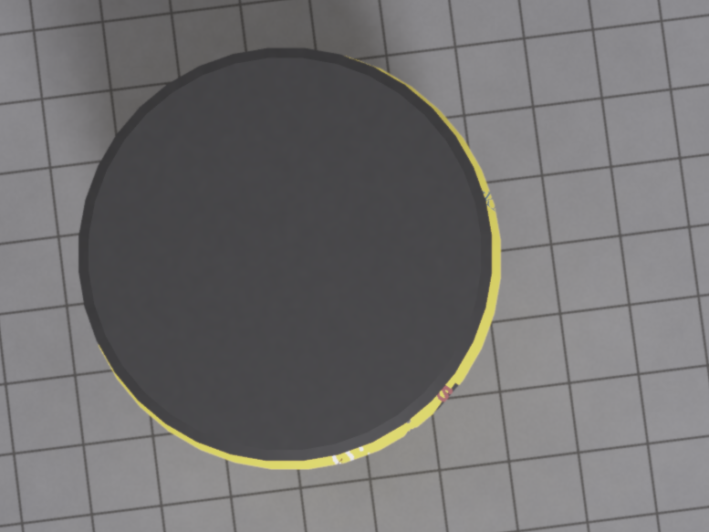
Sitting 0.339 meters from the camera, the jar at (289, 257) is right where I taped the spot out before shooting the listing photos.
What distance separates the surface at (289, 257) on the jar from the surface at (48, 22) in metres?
around 0.205 meters

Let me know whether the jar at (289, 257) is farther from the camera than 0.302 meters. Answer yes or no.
yes

